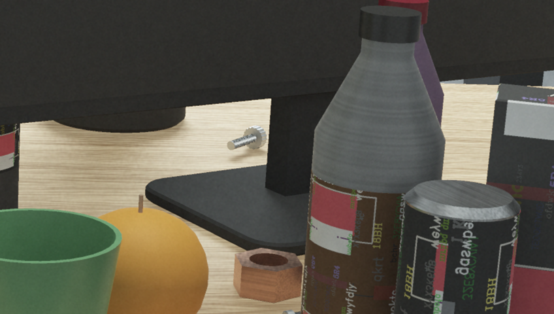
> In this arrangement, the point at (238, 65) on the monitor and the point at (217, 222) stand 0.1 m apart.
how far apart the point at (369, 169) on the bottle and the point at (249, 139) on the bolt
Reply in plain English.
The distance from the point at (369, 169) on the bottle to the point at (249, 139) on the bolt is 0.496 m.
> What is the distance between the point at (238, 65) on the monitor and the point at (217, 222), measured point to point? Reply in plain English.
Taking depth into account, the point at (238, 65) on the monitor and the point at (217, 222) are 0.1 m apart.
